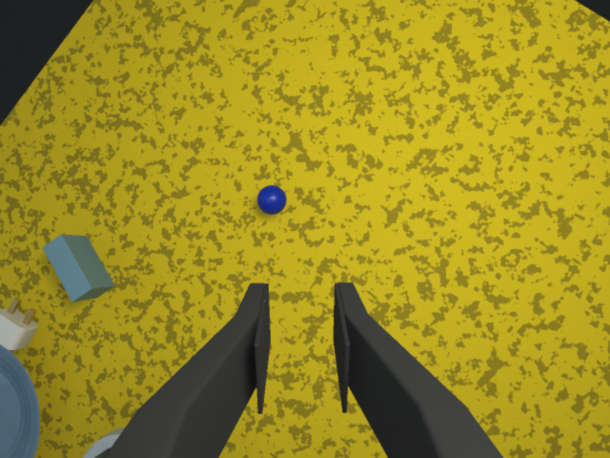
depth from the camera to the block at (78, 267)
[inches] around 15.4 inches
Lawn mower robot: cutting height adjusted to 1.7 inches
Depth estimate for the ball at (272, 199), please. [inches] around 15 inches
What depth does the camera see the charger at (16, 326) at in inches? around 16.2 inches
